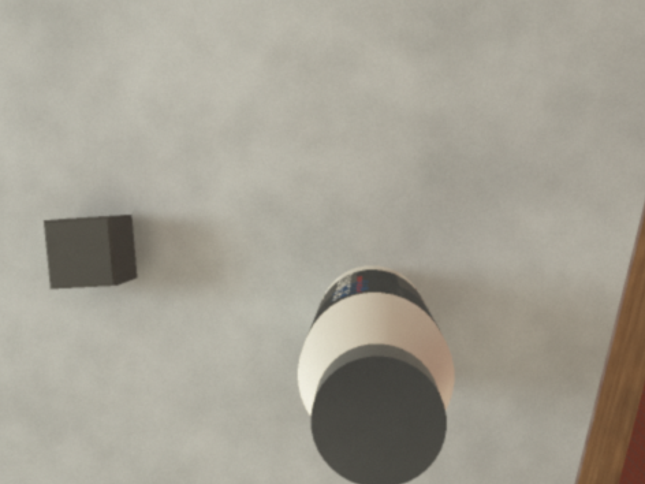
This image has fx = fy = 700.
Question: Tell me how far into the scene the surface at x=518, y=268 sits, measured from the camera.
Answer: I'd estimate 11 inches.

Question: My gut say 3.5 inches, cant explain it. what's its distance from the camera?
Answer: The depth is 11 inches.

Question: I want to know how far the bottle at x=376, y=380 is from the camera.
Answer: Around 6 inches.

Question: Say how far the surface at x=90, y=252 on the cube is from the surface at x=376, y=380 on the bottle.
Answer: Looks like 5.9 inches.

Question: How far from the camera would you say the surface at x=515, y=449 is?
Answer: It's 11.2 inches away.

